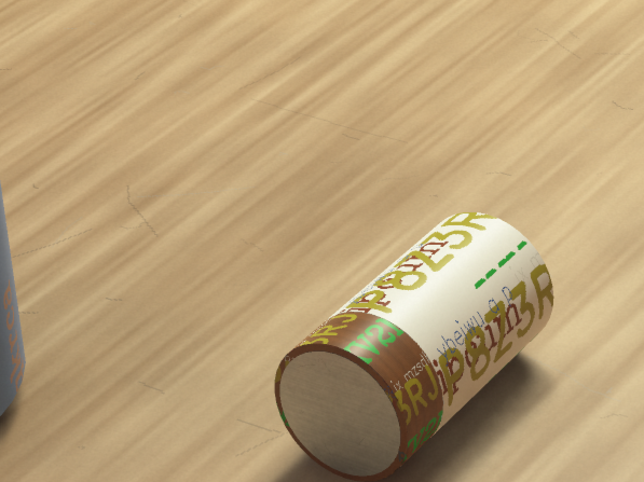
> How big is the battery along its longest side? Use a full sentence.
The overall length of the battery works out to 6.8 centimetres.
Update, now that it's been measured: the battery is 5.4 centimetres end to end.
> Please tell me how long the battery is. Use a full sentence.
The span of the battery along its longest direction is 5.4 centimetres.
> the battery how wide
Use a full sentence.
Measured across, the battery comes to 2.5 centimetres.
